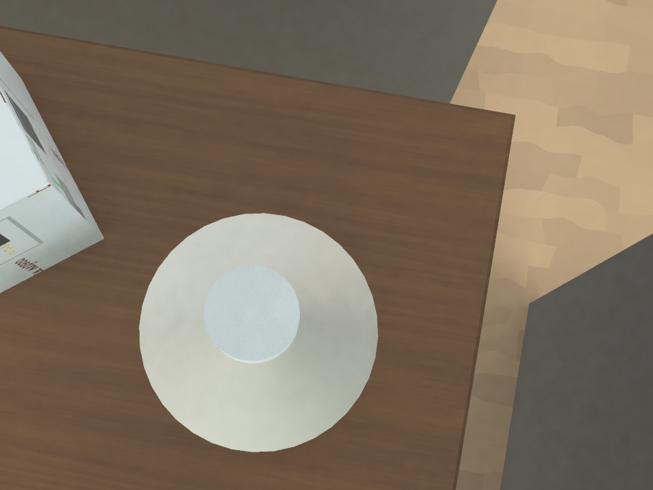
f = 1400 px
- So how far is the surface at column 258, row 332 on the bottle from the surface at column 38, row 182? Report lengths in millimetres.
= 187
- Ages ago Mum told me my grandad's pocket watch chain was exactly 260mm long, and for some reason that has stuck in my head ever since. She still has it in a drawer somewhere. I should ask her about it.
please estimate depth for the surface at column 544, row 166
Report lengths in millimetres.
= 1704
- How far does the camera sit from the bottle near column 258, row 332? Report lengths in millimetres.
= 438
